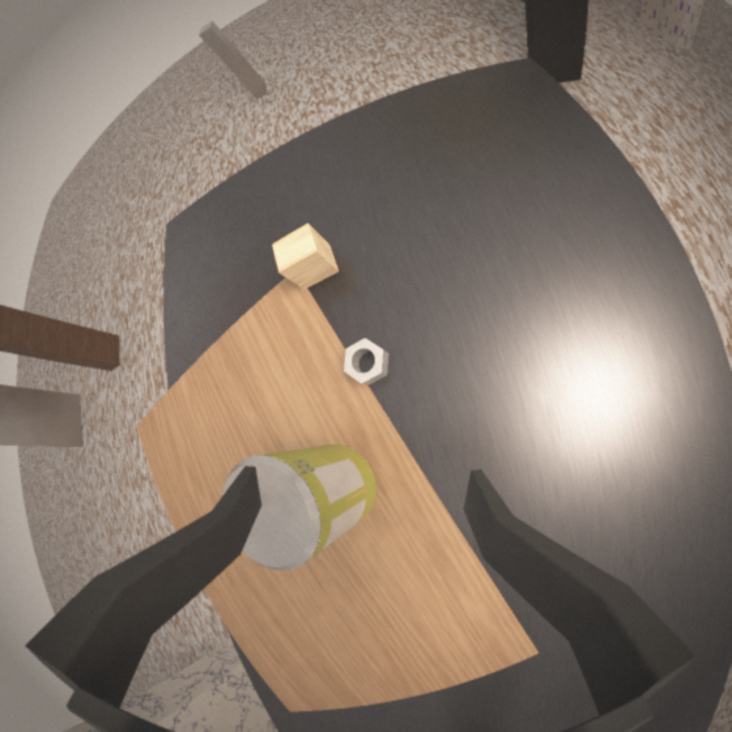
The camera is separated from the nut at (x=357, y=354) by 28.1 centimeters.
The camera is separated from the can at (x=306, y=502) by 17 centimeters.
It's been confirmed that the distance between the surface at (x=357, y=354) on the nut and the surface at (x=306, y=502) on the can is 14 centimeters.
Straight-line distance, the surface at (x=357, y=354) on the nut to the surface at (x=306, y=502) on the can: 14 centimeters.
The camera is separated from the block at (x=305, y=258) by 26.8 centimeters.
